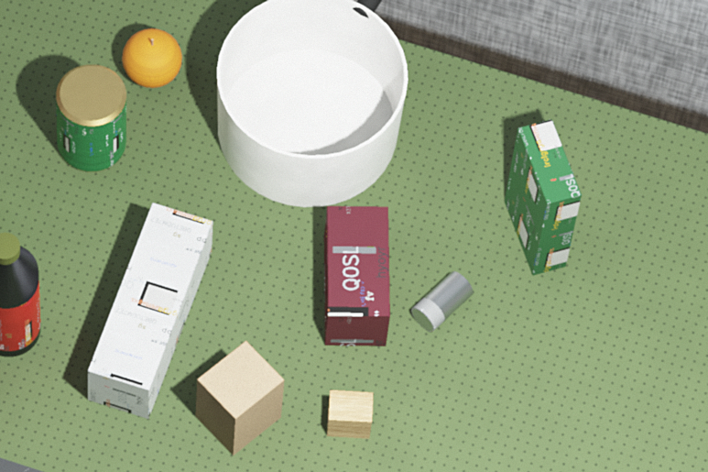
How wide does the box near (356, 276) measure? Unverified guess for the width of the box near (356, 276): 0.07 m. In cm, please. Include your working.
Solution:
Depth ≈ 428.2 cm
Edges: (324, 276), (388, 276)
Size in pixels = 388 - 324 = 64 px
Focal length ≈ 4120 px
Physical size = depth * size in pixels / focal length = 428.2 * 64 / 4120 = 6.7 cm
